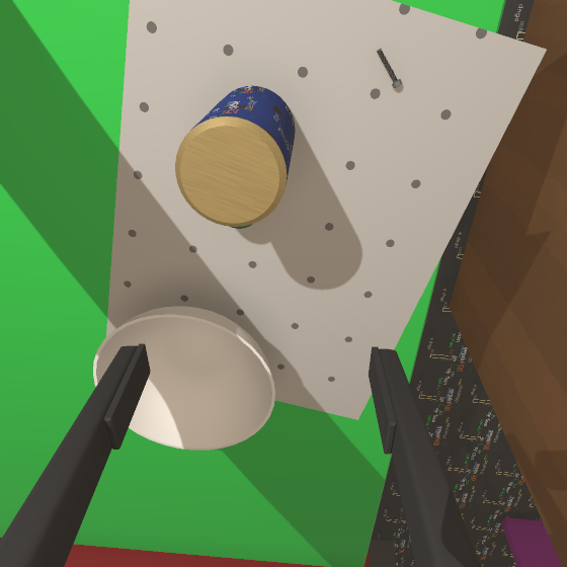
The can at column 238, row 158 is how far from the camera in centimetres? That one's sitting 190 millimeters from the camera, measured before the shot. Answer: 19 cm
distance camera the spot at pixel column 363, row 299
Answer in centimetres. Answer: 32.8 cm
